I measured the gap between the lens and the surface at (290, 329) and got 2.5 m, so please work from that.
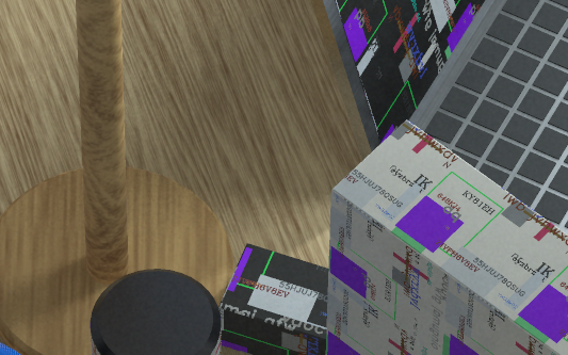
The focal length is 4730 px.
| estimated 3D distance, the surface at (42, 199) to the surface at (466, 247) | 0.4 m |
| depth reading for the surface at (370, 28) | 2.5 m |
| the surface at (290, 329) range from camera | 2.5 m |
